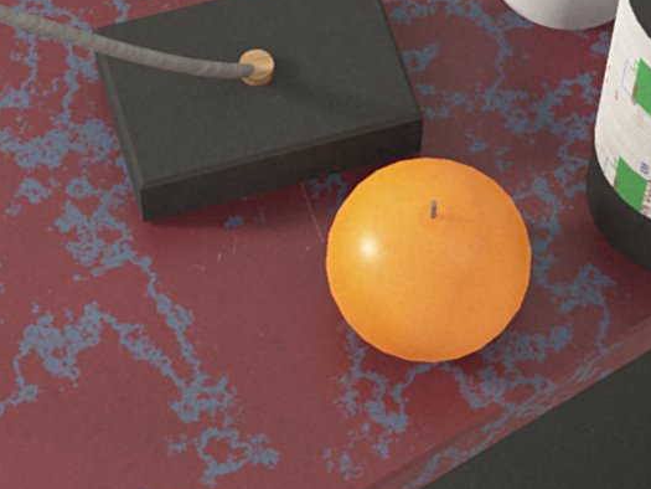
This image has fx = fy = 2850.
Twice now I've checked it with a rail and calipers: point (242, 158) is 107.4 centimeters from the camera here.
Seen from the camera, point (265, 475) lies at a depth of 104.8 centimeters.
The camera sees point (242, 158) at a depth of 107.4 centimeters.
